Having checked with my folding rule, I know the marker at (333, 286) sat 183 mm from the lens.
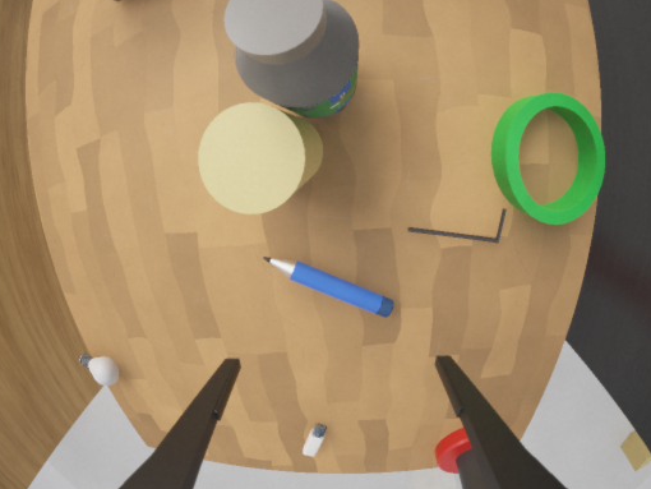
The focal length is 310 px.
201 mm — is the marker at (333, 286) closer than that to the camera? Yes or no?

Yes.

